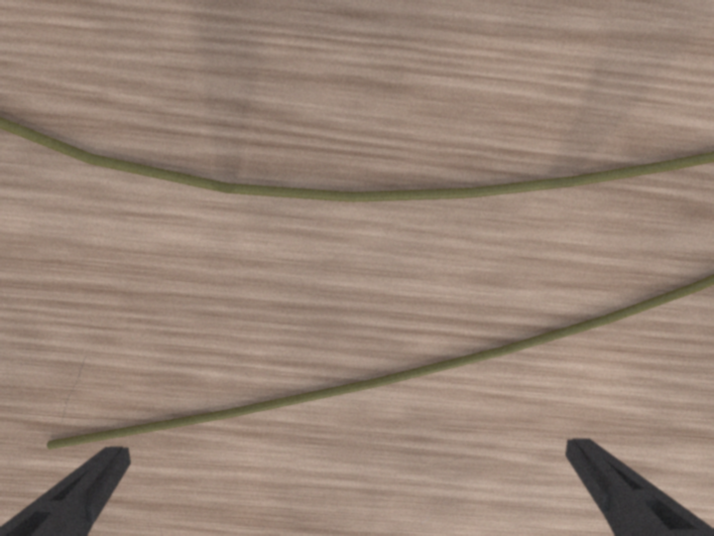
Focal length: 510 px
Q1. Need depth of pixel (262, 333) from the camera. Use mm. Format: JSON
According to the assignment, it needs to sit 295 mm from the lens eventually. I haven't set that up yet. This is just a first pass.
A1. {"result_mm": 172}

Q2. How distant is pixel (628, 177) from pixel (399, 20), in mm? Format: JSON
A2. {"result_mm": 82}

